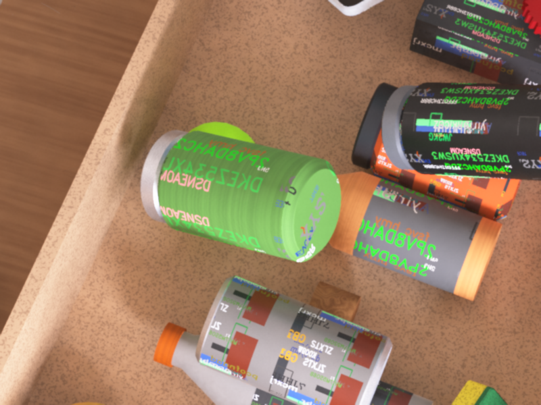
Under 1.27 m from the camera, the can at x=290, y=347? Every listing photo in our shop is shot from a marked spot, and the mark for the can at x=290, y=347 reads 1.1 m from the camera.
yes

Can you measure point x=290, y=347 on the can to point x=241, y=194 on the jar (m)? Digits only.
0.09

